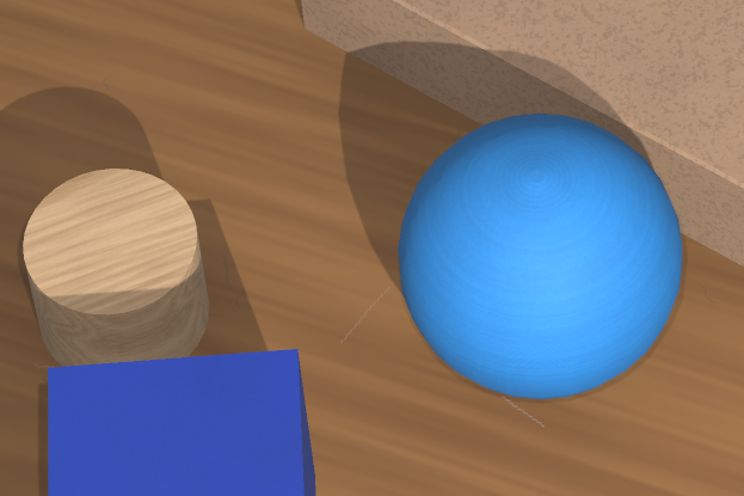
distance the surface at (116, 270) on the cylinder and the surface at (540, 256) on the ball approx 10.6 cm
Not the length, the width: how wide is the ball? About 6.5 cm across.
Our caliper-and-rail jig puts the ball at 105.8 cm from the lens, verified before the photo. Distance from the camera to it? I'll go with the given 105.8 cm.
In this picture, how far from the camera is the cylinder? 109.5 cm from the camera.
